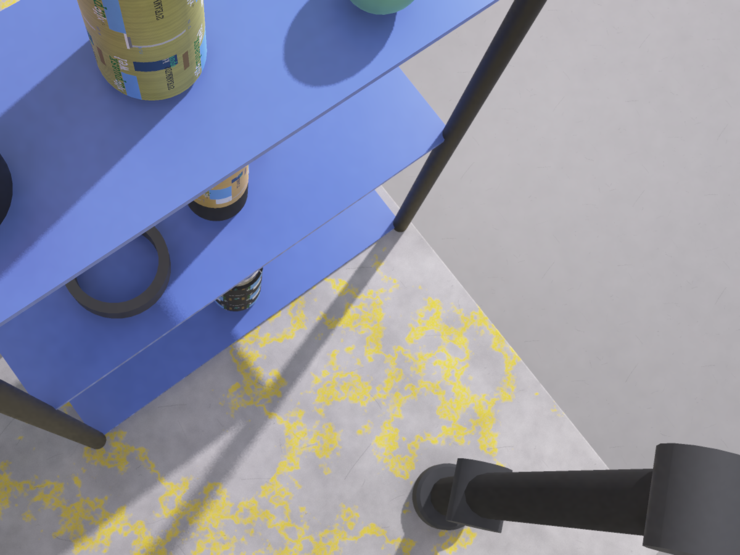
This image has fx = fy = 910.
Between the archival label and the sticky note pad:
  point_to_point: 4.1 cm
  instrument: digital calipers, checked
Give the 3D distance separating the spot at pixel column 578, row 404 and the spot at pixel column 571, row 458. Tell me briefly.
approx 67.5 cm

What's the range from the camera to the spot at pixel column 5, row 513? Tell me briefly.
The depth is 105.5 cm.

